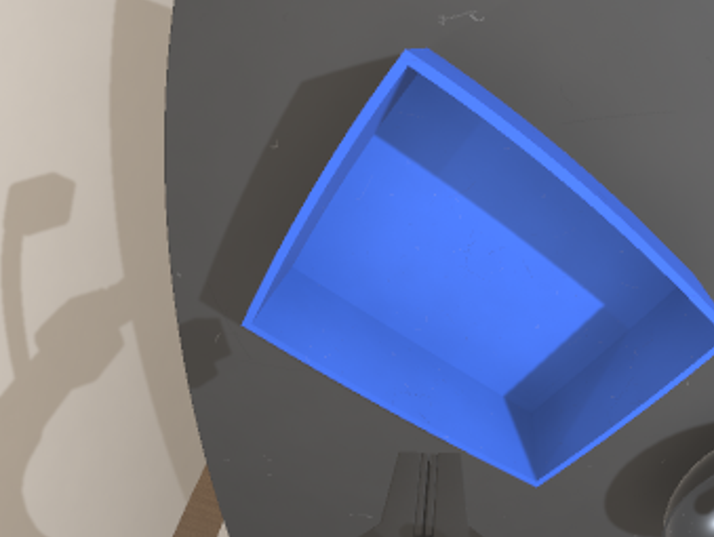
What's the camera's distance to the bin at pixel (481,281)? 234 millimeters
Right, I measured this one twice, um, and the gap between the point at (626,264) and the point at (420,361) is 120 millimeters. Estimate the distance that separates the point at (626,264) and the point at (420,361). 120 millimeters
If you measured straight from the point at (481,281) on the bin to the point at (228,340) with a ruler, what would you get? 163 millimeters
